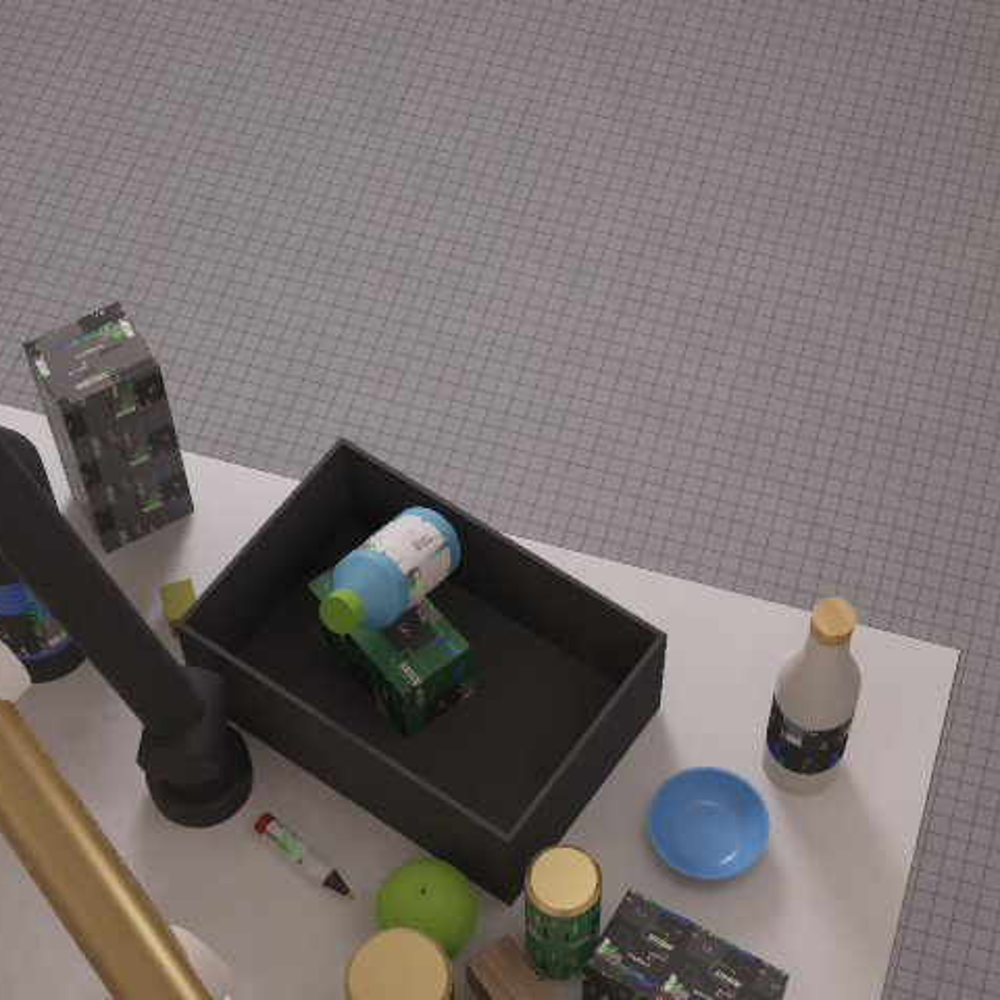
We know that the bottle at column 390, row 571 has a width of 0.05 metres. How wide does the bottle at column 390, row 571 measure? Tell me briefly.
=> The span of the bottle at column 390, row 571 from edge to edge is 0.05 metres.
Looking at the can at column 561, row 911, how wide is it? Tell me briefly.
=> In reality, the can at column 561, row 911 is 0.04 metres wide.
